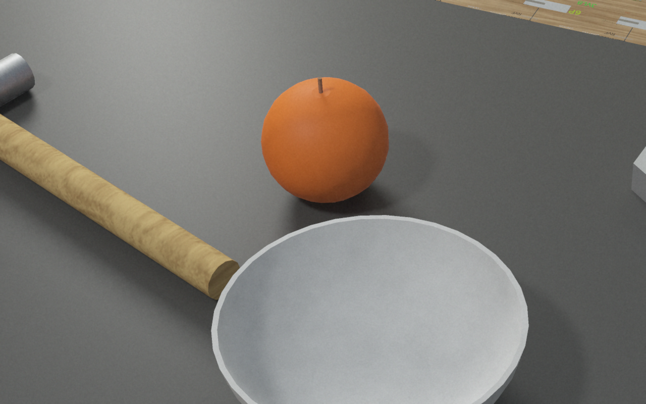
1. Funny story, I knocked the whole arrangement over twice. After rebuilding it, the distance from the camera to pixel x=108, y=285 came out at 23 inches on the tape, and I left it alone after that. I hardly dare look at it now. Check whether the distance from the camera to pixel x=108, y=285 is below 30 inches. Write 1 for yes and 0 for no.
1
